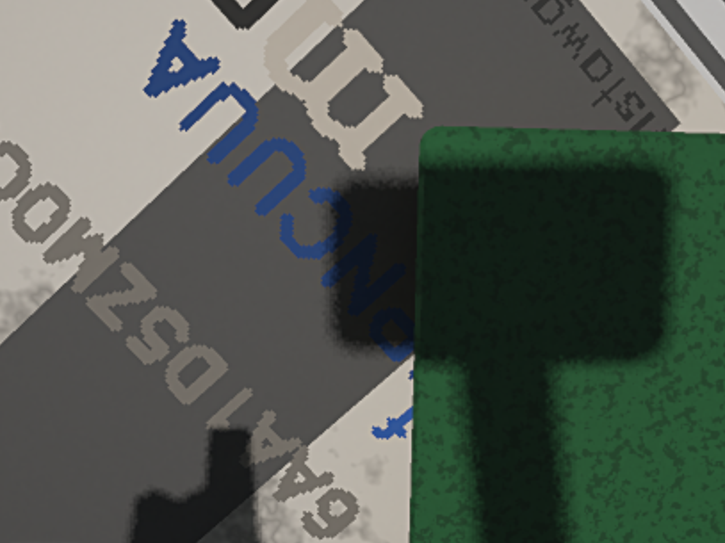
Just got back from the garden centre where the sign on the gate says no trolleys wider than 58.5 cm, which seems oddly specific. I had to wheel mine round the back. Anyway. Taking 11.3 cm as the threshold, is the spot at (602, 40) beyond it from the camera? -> Yep
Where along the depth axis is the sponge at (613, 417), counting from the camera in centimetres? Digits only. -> 14.6
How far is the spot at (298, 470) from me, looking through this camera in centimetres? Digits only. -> 18.3
